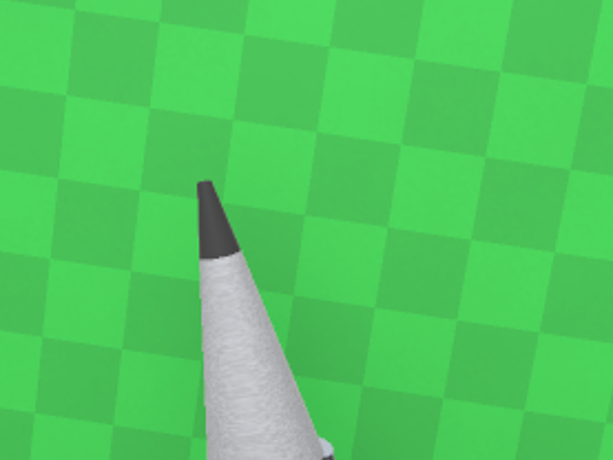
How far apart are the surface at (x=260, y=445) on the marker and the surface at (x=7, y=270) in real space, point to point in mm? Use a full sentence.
The straight-line distance between the surface at (x=260, y=445) on the marker and the surface at (x=7, y=270) is 40 mm.
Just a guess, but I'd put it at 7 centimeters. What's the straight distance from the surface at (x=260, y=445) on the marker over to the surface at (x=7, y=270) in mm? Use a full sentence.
The direct distance between the surface at (x=260, y=445) on the marker and the surface at (x=7, y=270) works out to 40 mm.
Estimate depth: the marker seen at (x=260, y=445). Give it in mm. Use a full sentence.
Along the camera's viewing axis, the marker seen at (x=260, y=445) is 109 mm out.
